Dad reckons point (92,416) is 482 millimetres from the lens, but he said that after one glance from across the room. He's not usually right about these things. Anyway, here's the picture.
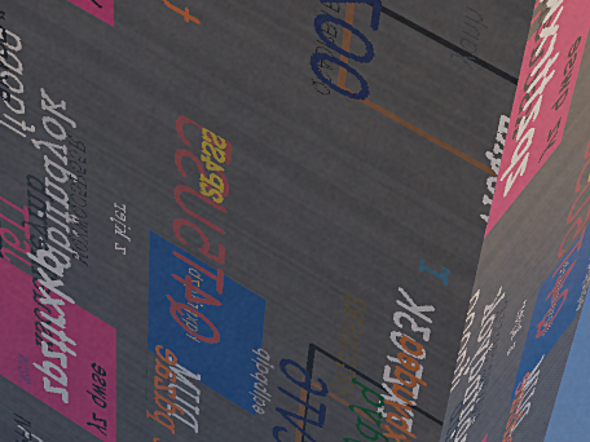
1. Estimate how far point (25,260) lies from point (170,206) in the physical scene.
39 millimetres.
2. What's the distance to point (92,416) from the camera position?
325 millimetres.
